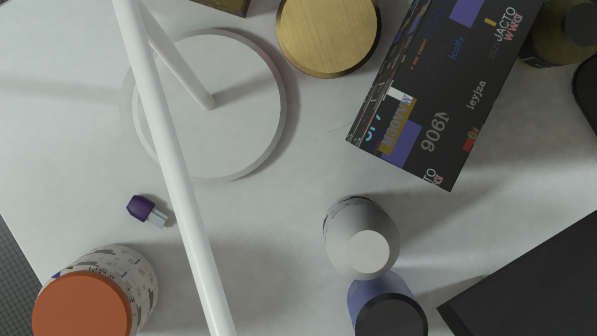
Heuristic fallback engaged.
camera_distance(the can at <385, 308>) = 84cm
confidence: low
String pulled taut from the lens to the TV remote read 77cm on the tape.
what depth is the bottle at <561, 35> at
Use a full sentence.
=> The bottle at <561, 35> is at a depth of 80cm.
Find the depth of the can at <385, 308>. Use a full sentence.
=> The camera sees the can at <385, 308> at a depth of 81cm.
